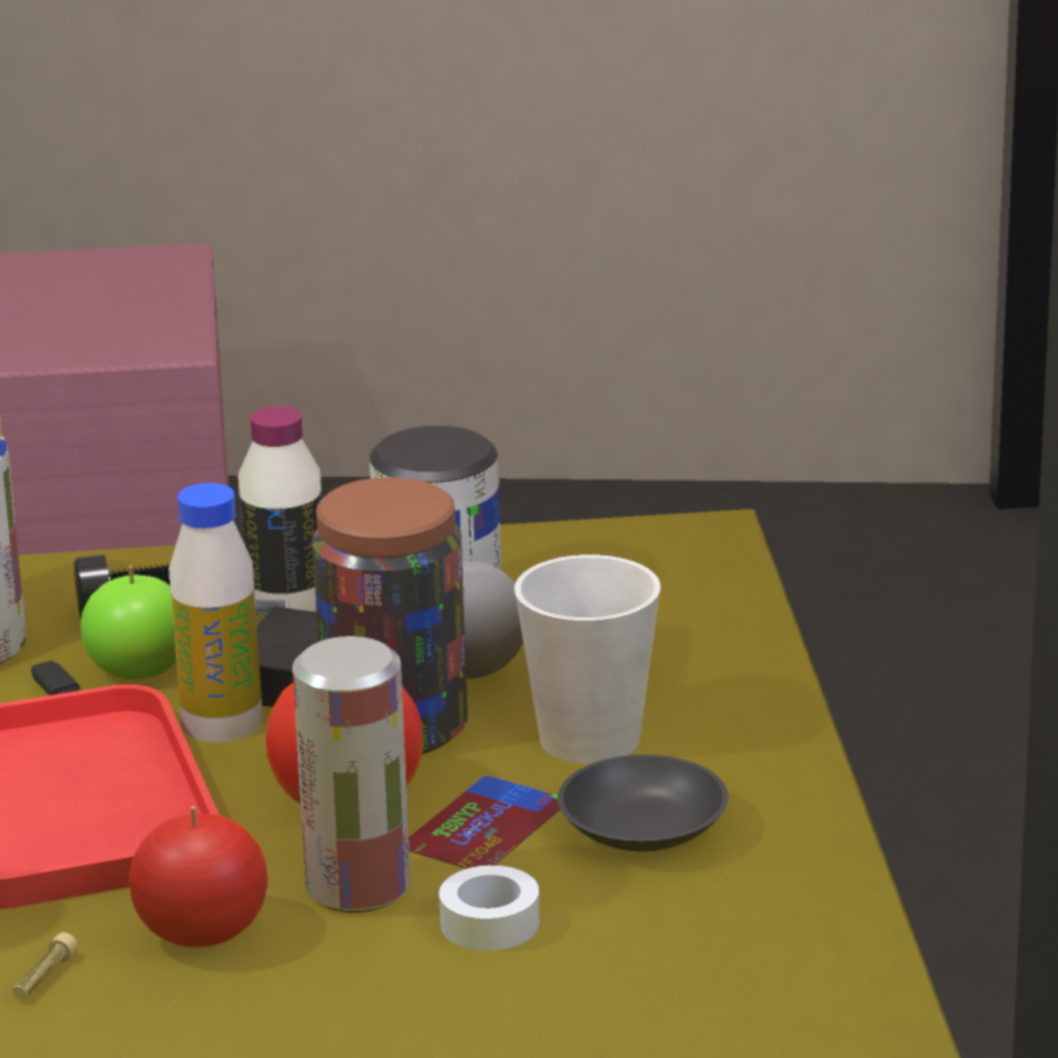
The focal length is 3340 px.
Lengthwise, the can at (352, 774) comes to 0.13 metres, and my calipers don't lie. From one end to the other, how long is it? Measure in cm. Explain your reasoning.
Actual size = 13.0 cm (as stated)
There's nothing to calculate: the length is 13.0 cm.
